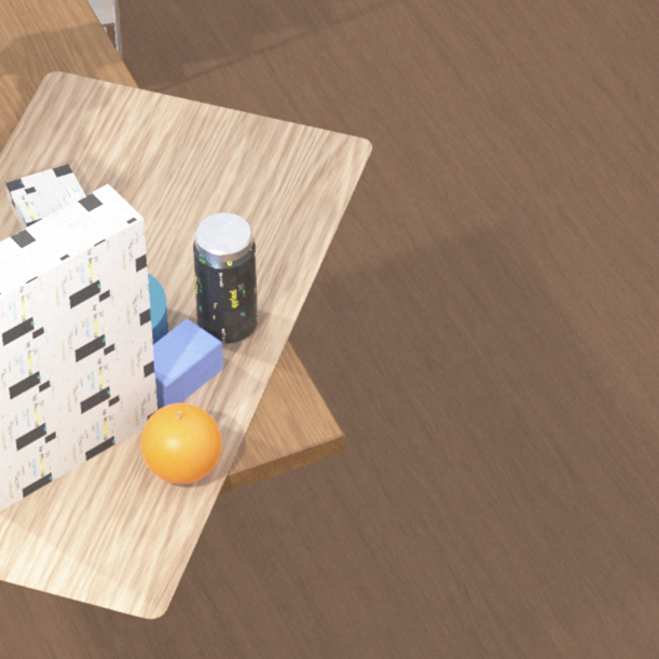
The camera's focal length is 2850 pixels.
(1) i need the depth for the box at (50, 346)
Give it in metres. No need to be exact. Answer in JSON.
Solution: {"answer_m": 2.7}
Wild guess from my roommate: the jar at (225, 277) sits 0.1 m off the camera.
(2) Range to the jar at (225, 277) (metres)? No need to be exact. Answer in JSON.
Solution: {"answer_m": 2.8}
